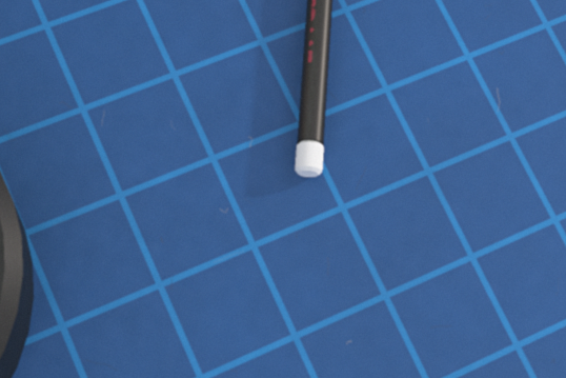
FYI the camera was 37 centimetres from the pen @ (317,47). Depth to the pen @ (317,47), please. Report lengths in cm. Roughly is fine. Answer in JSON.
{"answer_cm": 37}

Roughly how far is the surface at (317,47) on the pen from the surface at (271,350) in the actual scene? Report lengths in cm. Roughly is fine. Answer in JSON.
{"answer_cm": 9}

